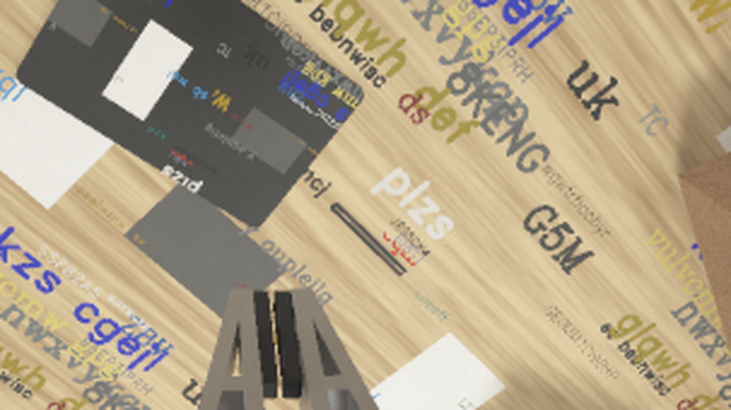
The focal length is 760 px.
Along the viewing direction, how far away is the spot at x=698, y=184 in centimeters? 24.8
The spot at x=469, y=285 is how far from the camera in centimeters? 26
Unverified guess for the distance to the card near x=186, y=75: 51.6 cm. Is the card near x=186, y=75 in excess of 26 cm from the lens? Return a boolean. False
